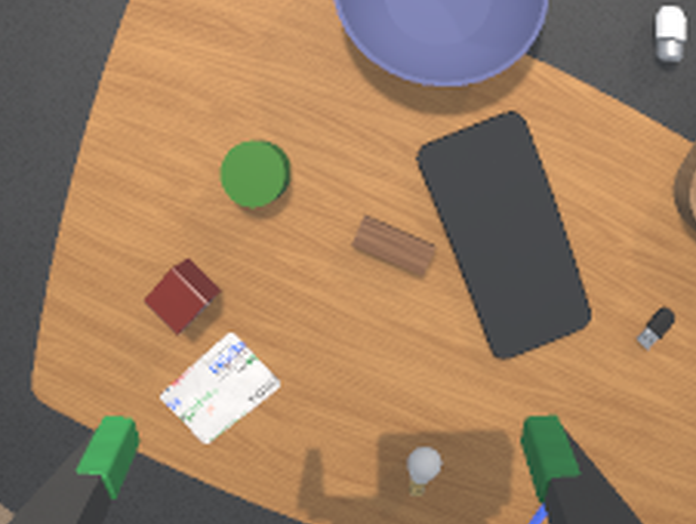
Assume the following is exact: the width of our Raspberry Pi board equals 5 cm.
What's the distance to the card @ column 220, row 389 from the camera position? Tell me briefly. Depth: 40.8 cm.
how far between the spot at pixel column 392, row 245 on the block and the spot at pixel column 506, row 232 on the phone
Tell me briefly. Straight line: 7.5 cm.
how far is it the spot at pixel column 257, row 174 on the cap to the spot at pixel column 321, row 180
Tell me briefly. Just about 4.5 cm.
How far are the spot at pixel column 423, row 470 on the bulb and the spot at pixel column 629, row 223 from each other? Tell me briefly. Roughly 22.5 cm in a straight line.
